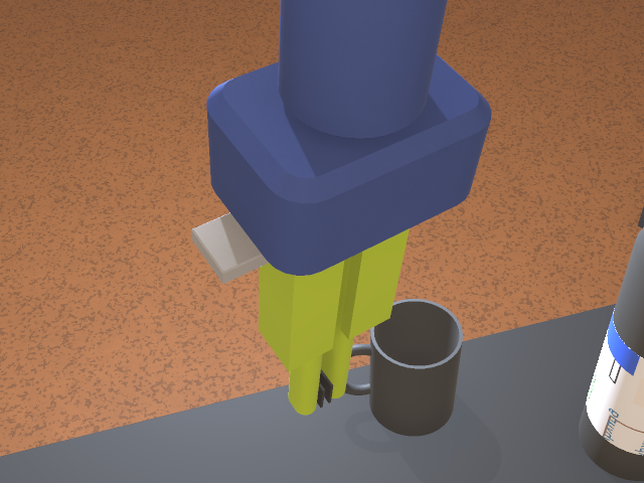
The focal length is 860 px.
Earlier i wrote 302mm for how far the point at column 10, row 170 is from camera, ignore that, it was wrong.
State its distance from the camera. 2090mm
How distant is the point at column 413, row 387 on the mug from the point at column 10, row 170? 1615mm
